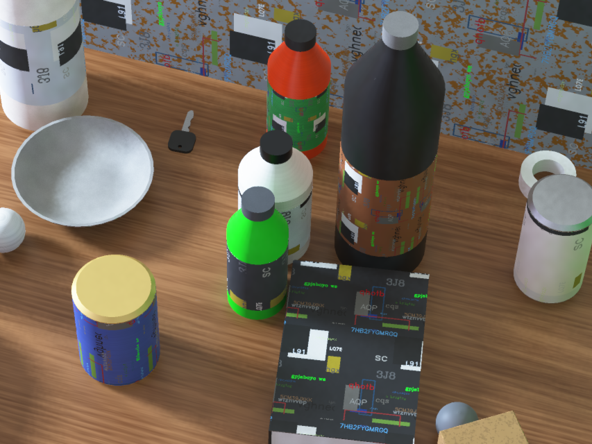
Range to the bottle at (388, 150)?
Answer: 5.5ft.
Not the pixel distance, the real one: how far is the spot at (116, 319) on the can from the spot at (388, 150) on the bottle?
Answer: 0.9ft.
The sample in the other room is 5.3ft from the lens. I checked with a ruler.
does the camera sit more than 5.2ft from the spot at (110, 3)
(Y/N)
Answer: Y.
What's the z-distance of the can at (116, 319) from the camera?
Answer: 5.4ft.
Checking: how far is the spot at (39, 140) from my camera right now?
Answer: 6.2ft.
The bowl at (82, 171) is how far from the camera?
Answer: 6.2ft.
